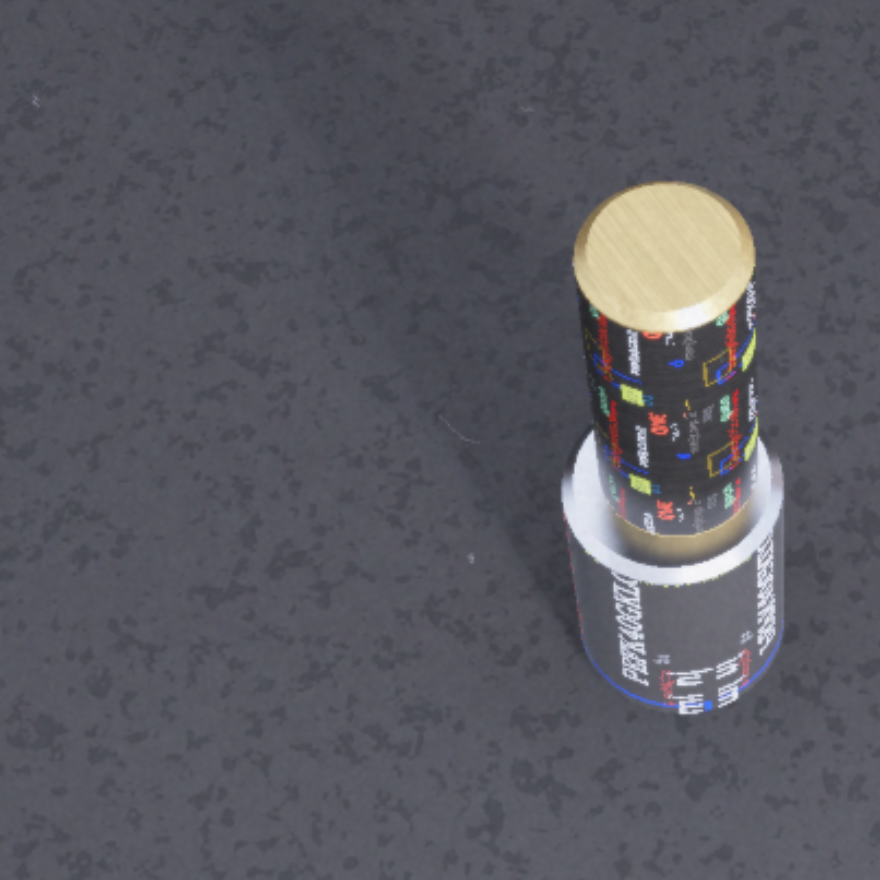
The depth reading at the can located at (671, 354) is 807 mm.
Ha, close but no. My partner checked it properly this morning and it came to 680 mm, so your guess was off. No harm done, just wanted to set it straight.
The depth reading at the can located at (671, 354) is 680 mm.
